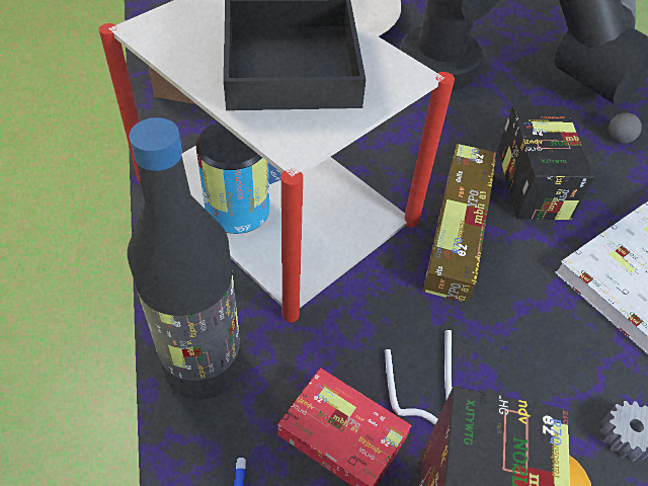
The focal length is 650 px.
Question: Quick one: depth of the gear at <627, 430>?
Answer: roughly 58.8 cm

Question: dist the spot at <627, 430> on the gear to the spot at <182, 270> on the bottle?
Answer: roughly 42.5 cm

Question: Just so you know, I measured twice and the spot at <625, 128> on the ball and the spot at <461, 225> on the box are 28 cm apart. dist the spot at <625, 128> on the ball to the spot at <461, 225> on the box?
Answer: 28 cm

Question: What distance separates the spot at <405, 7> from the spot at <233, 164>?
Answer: roughly 51.5 cm

